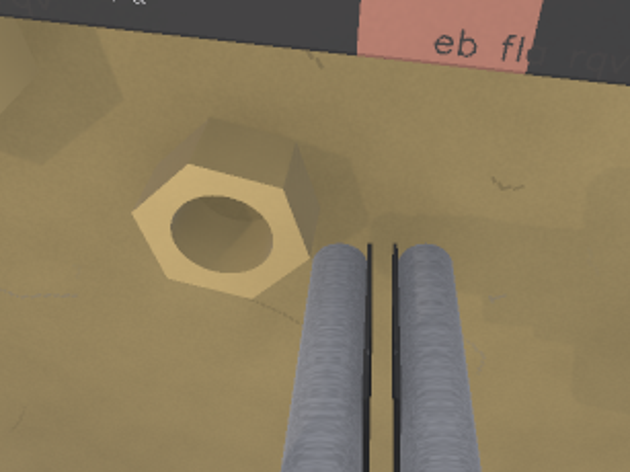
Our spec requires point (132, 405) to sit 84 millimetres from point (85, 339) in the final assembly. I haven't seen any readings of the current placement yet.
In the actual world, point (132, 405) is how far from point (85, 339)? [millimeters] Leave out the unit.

23

